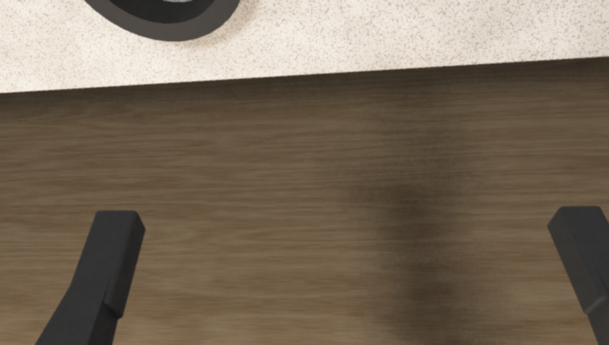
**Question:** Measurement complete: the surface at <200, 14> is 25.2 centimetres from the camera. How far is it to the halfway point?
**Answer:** 12.6 centimetres

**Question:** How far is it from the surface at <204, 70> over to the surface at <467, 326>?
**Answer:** around 37.2 centimetres

